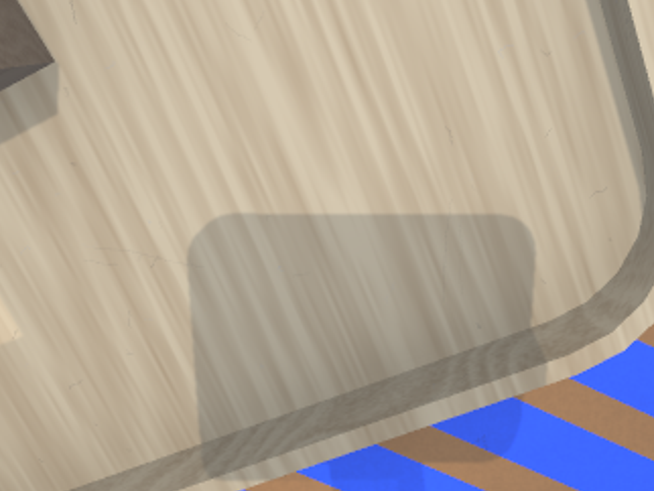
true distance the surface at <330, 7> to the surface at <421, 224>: 0.034 metres
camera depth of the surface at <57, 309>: 0.127 metres
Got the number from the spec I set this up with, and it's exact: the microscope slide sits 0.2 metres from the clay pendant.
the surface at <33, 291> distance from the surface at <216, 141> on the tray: 0.038 metres
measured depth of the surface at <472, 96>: 0.112 metres
